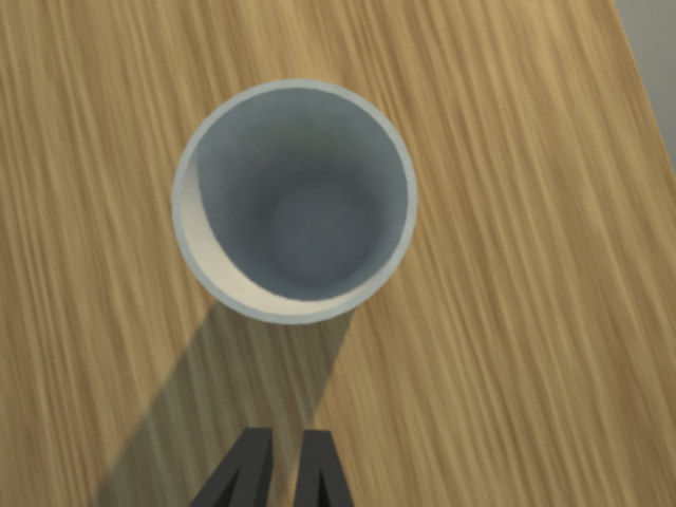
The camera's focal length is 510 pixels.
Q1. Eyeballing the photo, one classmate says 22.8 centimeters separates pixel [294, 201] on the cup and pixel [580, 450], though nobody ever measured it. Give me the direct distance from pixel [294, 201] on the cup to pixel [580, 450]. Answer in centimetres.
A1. 17.8 cm.

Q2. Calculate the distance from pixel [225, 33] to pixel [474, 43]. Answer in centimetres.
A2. 12.8 cm.

